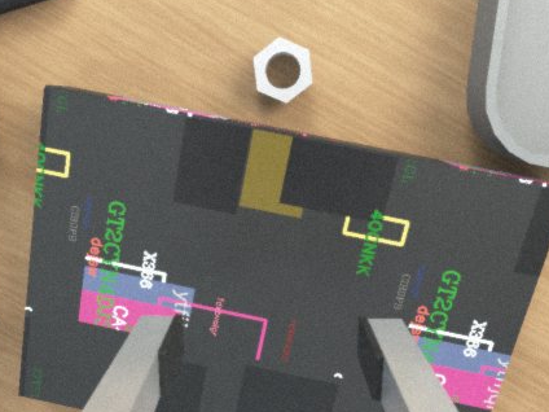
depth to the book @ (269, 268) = 17 cm
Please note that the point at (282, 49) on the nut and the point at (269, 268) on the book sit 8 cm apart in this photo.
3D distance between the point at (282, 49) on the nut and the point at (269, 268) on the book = 8 cm
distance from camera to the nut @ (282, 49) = 17 cm
